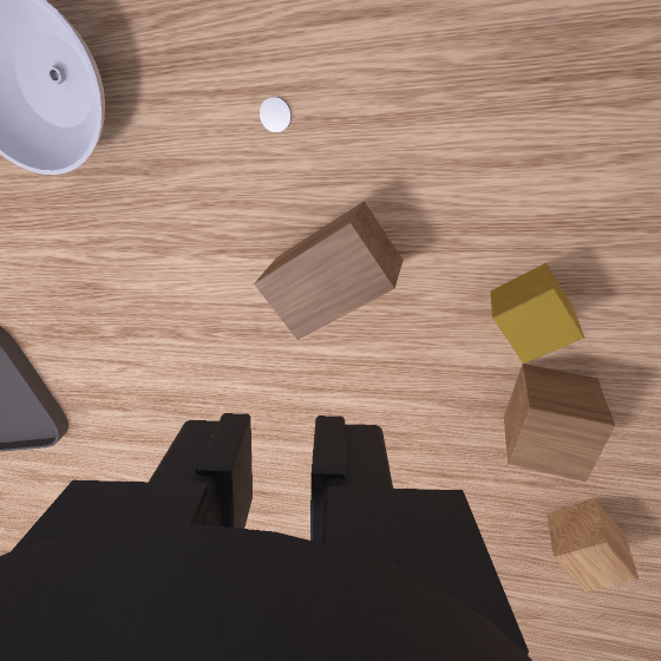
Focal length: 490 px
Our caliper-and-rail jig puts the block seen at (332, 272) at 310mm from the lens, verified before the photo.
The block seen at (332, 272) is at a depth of 310mm.
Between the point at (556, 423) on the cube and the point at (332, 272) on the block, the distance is 175mm.
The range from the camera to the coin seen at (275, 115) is 313mm.
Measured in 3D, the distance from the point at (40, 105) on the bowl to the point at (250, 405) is 280mm.
